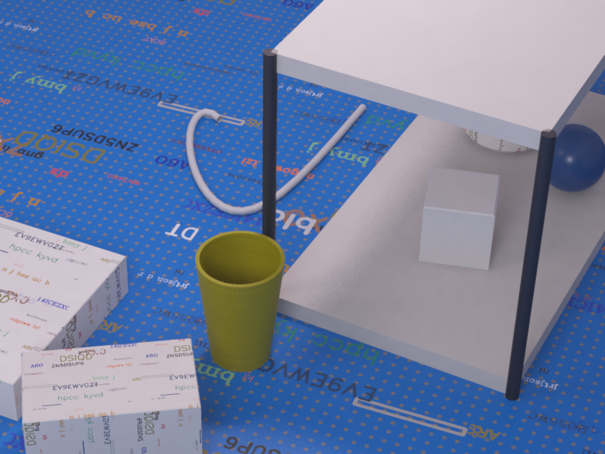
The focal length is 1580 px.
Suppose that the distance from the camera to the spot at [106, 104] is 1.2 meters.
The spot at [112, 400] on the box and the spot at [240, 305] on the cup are 0.103 meters apart.
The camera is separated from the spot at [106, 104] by 1.2 meters.
